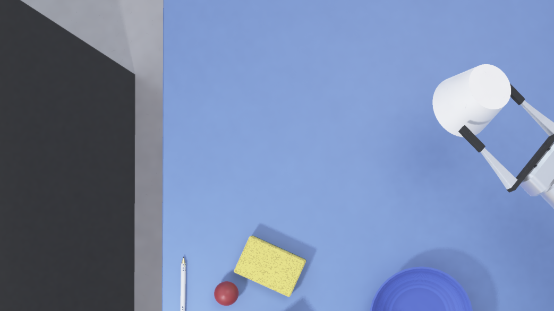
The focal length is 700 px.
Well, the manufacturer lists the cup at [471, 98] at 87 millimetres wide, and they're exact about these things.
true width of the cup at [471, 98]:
87 millimetres
